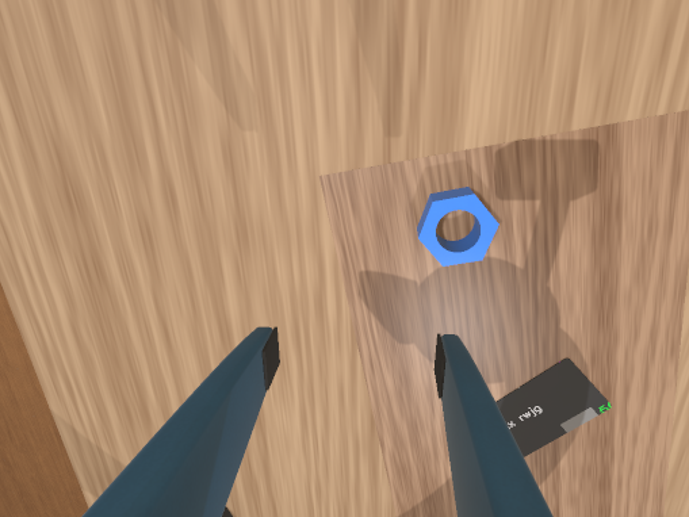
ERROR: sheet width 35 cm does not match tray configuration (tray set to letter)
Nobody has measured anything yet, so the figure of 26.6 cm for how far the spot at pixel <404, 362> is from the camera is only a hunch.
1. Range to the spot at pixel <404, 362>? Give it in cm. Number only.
27.8
